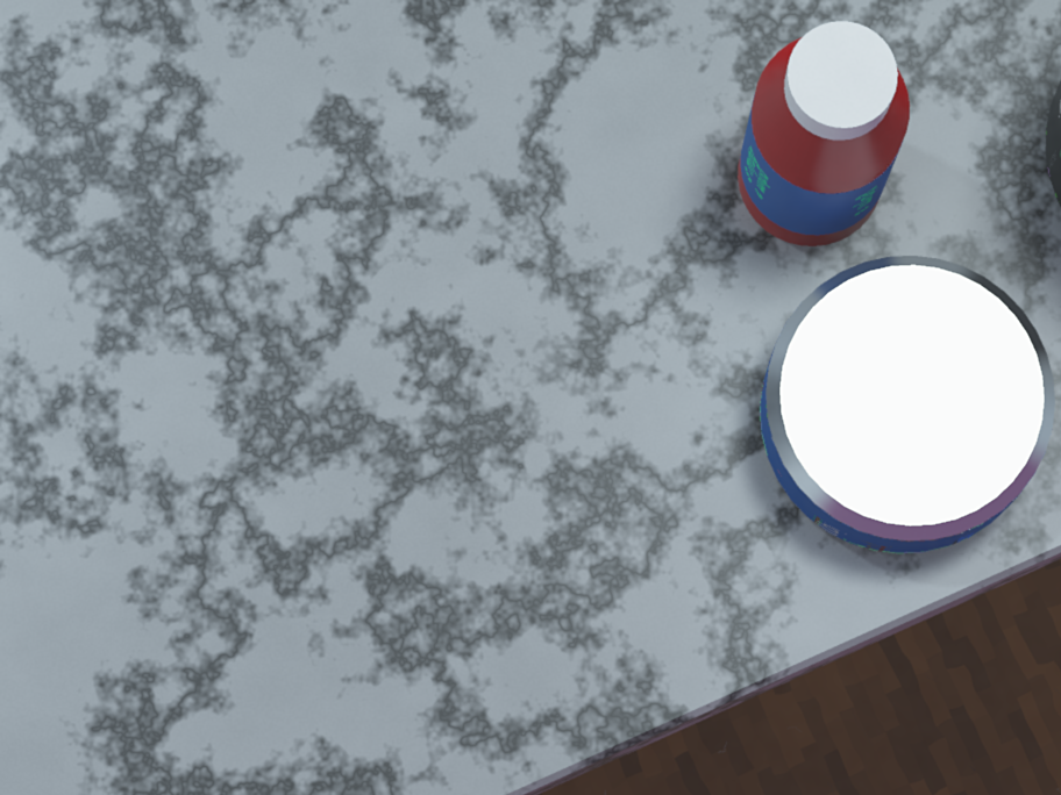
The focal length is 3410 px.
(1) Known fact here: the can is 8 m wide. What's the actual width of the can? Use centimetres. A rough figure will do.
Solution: 8 m can't be right. It looks like about 8 centimeters.
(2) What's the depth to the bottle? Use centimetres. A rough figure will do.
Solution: 94 centimeters
